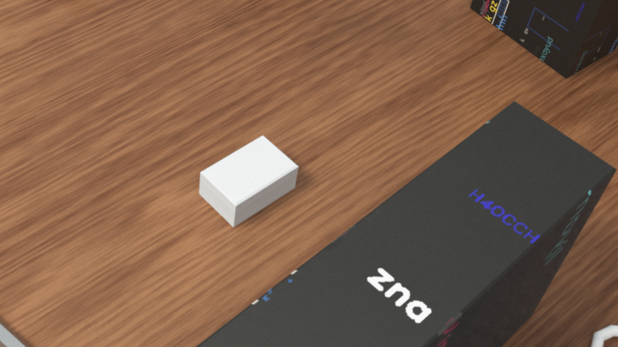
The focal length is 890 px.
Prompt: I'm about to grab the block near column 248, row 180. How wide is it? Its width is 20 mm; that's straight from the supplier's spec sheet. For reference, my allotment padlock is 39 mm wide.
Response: 20 mm.

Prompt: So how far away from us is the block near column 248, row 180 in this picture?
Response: 279 mm.

